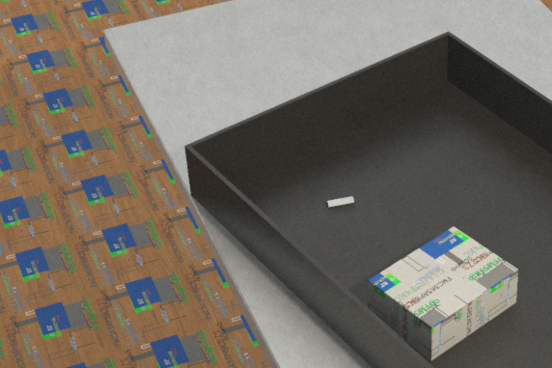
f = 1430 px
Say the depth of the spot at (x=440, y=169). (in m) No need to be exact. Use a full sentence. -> Along the camera's viewing axis, the spot at (x=440, y=169) is 1.8 m out.
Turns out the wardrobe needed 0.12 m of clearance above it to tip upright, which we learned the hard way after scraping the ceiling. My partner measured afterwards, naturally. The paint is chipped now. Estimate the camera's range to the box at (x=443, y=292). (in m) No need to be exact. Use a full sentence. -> The depth of the box at (x=443, y=292) is 1.5 m.
